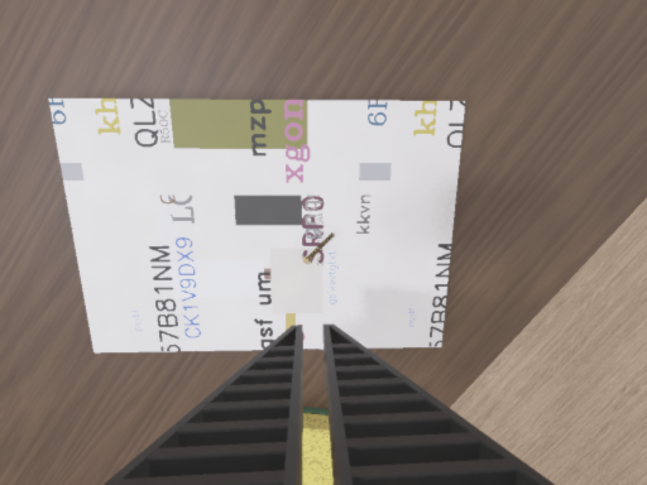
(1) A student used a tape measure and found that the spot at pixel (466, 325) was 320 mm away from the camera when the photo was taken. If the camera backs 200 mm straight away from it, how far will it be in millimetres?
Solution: 520
